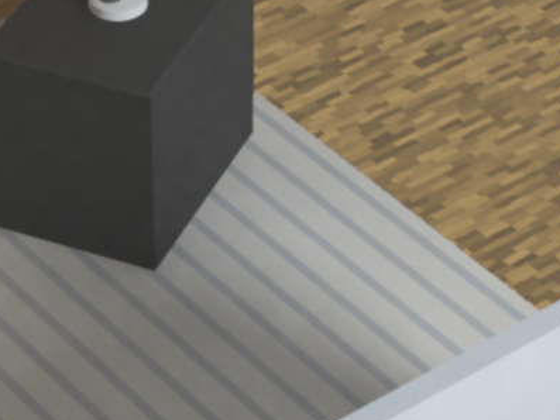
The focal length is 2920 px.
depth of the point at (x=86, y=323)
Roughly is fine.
The depth is 4 feet.

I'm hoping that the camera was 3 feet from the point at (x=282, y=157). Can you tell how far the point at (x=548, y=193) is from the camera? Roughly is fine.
Roughly 10 feet from the viewpoint.

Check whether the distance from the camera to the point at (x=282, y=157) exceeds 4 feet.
yep

